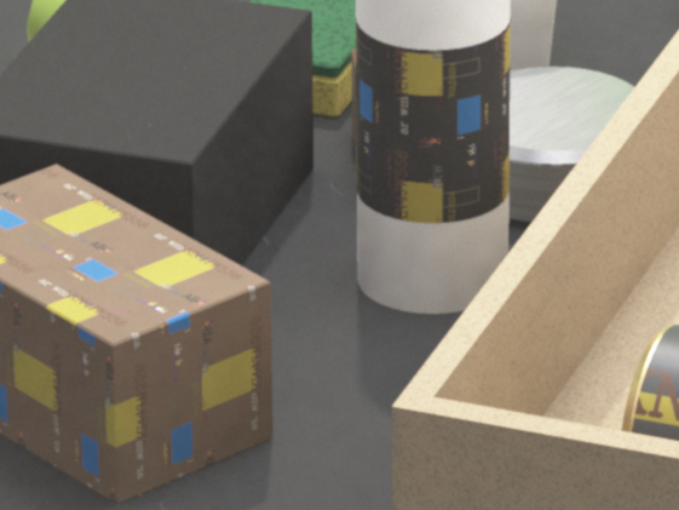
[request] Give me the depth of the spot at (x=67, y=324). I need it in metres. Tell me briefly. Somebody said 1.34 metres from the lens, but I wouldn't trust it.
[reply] The camera sees the spot at (x=67, y=324) at a depth of 2.13 metres.
